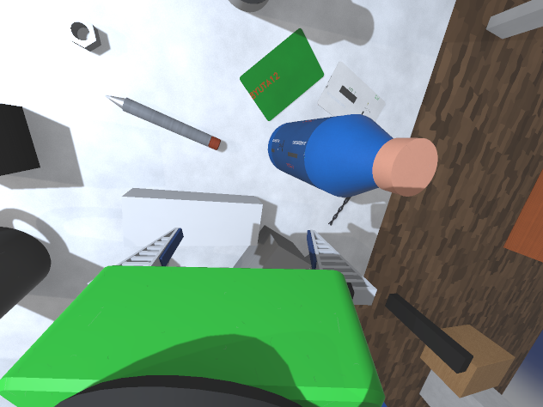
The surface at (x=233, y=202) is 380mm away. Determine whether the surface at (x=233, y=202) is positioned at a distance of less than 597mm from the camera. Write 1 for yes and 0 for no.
1
